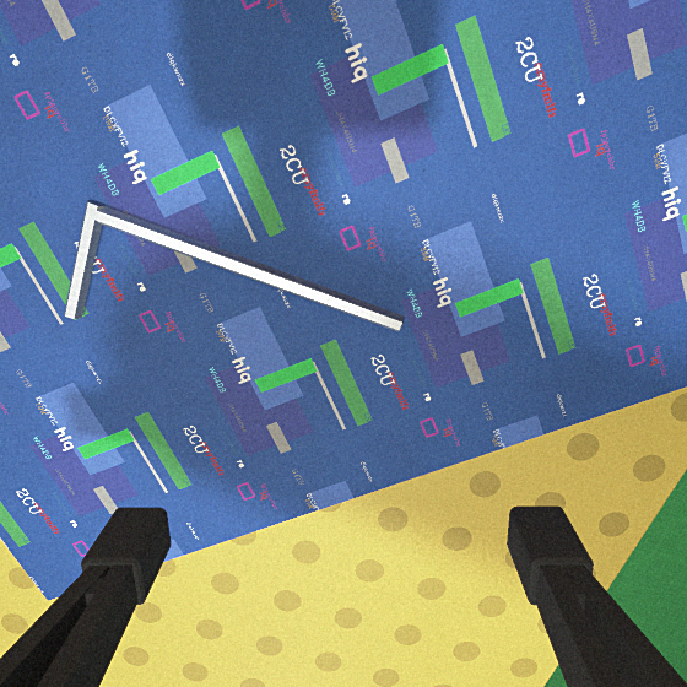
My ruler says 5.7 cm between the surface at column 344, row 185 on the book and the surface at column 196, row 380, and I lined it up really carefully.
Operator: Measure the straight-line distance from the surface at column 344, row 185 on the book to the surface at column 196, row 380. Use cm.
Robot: 5.7 cm
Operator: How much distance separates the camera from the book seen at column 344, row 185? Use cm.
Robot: approximately 12 cm
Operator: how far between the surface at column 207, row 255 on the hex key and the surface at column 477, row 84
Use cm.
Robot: approximately 6.4 cm
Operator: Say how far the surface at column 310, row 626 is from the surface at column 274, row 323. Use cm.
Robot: approximately 10.8 cm
